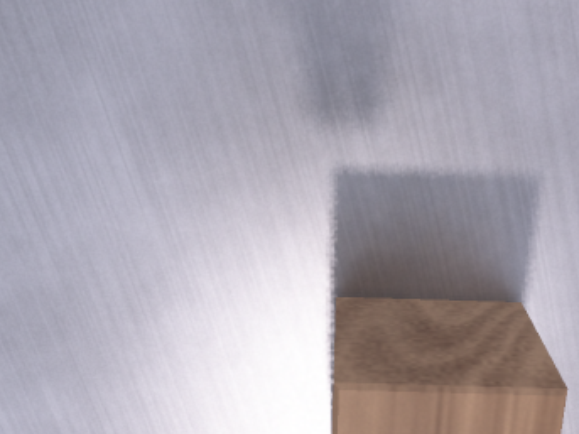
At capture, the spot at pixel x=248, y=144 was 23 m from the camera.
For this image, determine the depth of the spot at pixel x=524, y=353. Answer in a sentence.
That's 20 cm.
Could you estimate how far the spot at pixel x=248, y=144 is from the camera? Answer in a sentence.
That 23 m doesn't fit this picture. I'd estimate 22.6 cm.
